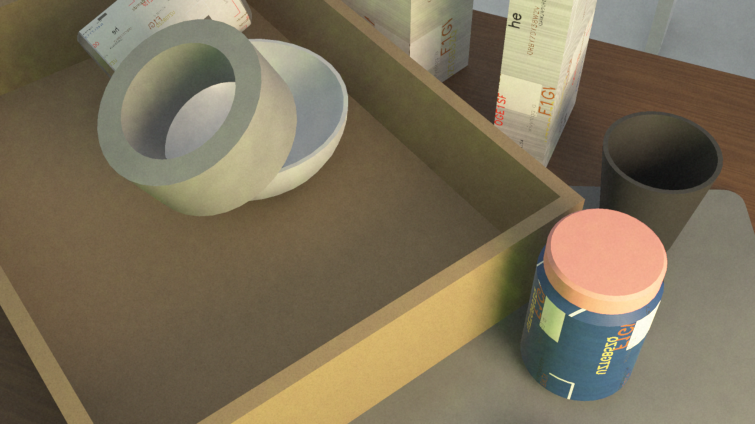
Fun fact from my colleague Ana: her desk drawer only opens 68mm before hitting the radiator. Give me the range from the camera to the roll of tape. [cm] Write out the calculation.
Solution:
True size ≈ 11.8 cm
Opposite edges: (120, 63), (279, 169)
Size in the image = sqrt((279 - 120)^2 + (169 - 63)^2) = 191 px
Focal length ≈ 880 px
Depth = focal length * true size / size in the image = 880 * 11.8 / 191 = 54.4 cm
